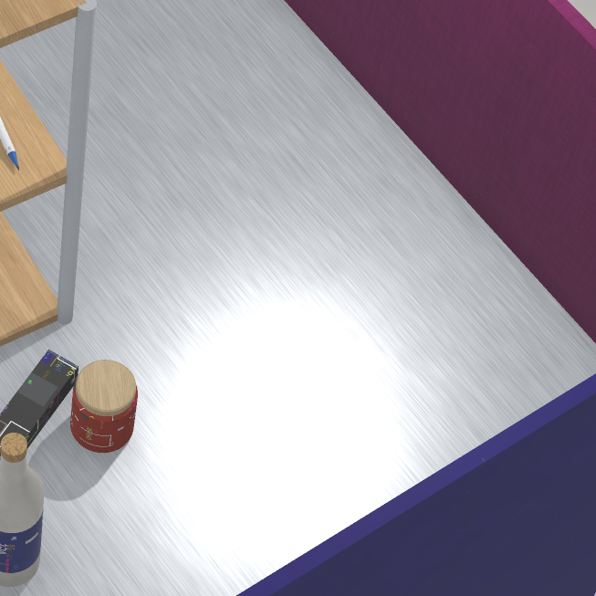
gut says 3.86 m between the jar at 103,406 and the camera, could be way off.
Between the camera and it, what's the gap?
2.94 m or so.
